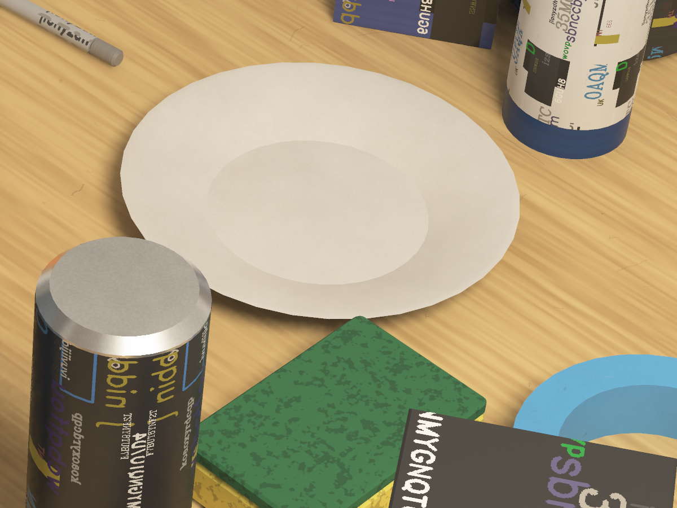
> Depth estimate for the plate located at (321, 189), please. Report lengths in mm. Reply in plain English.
Its depth is about 1094 mm.
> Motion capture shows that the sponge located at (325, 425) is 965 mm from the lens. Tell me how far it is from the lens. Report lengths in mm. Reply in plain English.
The camera is 965 mm from the sponge located at (325, 425).
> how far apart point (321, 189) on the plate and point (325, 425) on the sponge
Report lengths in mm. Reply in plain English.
It comes to 154 mm.
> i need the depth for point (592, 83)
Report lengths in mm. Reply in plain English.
Depth: 1107 mm.
